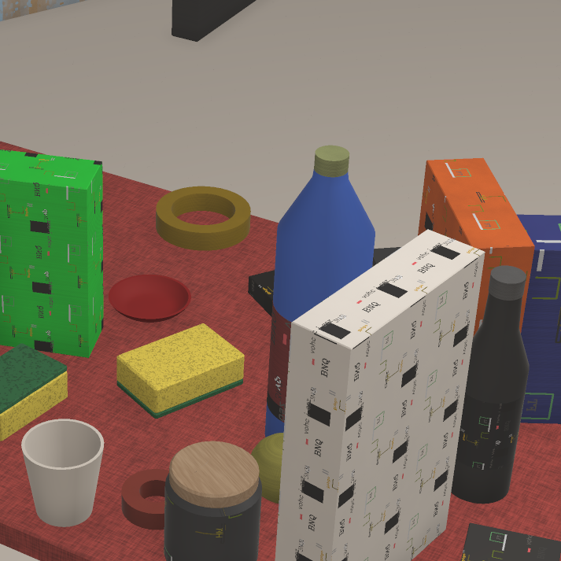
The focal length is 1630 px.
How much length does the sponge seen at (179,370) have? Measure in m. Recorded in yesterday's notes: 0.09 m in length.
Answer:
0.09
